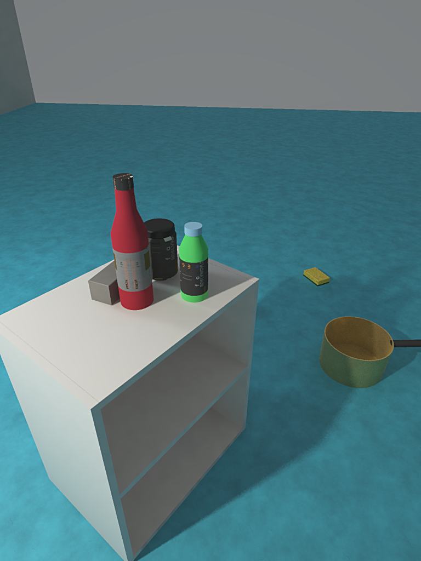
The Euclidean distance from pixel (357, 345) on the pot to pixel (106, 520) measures 36.4 inches.
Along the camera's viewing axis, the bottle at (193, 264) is 26 inches out.
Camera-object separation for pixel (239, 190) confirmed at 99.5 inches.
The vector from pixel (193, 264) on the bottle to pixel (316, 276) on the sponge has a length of 41.8 inches.
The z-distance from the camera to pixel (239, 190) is 99.5 inches.
